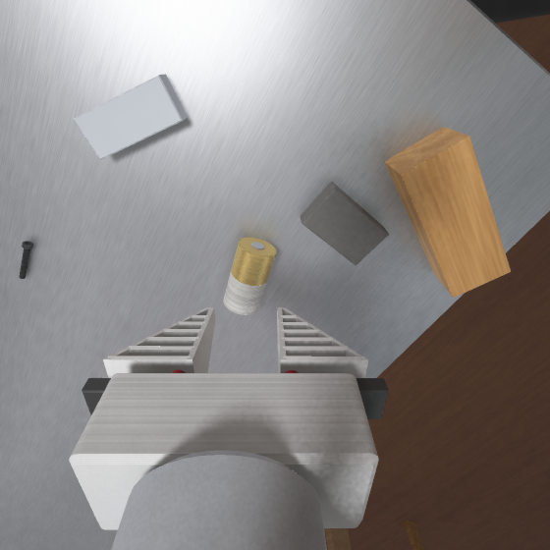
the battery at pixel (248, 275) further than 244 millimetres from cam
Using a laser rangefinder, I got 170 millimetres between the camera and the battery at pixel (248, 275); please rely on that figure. No.
